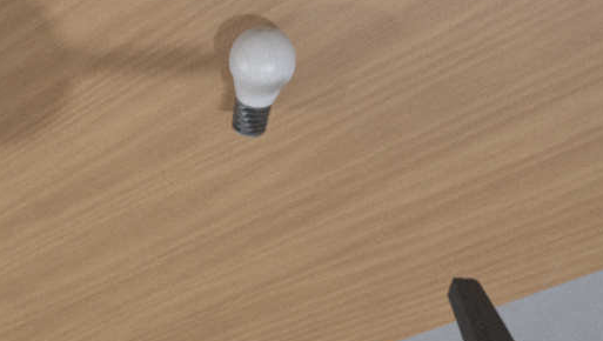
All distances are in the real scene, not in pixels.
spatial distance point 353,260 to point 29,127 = 138 mm
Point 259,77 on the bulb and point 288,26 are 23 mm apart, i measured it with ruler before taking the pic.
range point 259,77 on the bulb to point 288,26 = 23 mm
